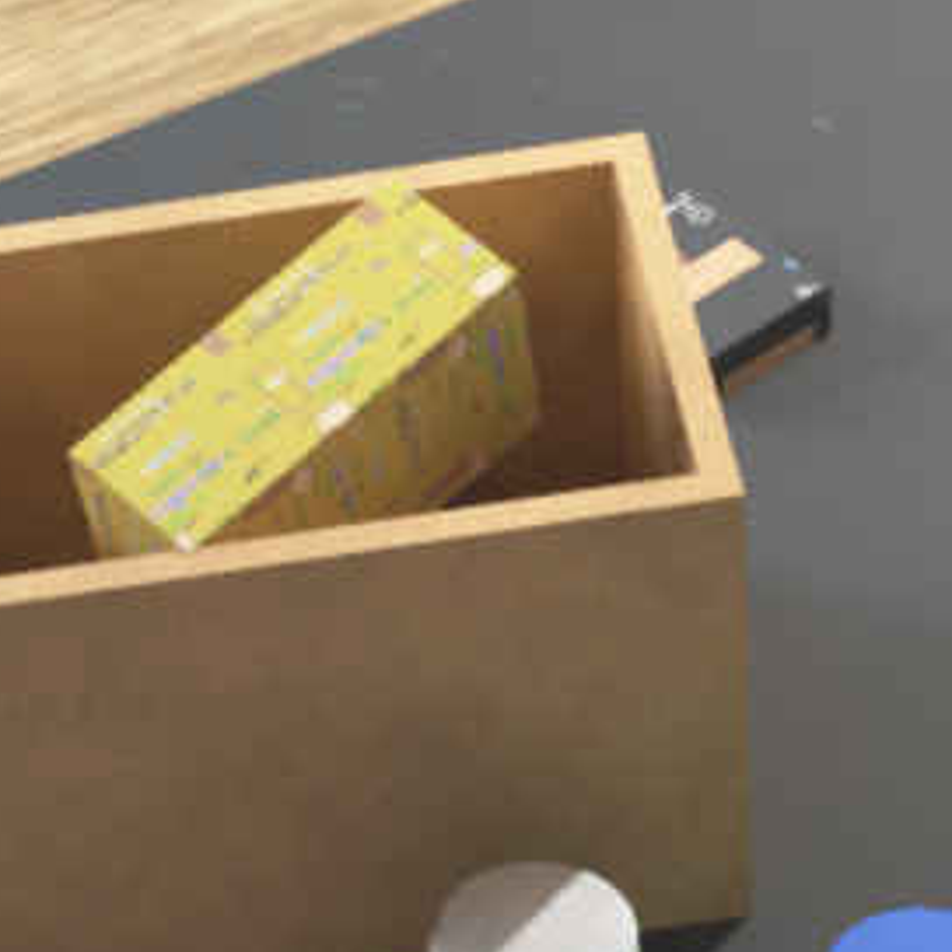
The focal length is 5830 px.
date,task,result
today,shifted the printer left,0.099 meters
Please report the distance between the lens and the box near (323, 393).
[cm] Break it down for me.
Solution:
True size ≈ 16.3 cm
Endpoints: (168, 552), (504, 267)
Apparent size = √((504 − 168)² + (552 − 267)²) = 441 px
Distance = focal length × true size ÷ apparent size = 5830 × 16.3 ÷ 441 = 215.5 cm
